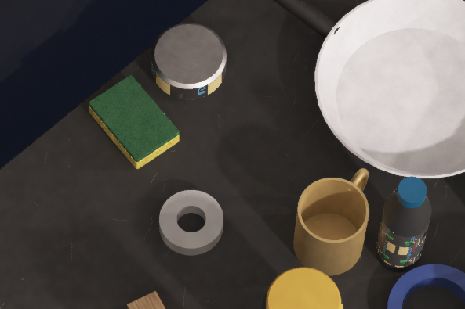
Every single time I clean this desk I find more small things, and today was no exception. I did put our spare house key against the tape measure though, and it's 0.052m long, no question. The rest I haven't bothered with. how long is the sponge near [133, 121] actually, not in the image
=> 0.1m
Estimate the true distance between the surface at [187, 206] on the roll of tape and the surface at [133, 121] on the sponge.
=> 0.12m
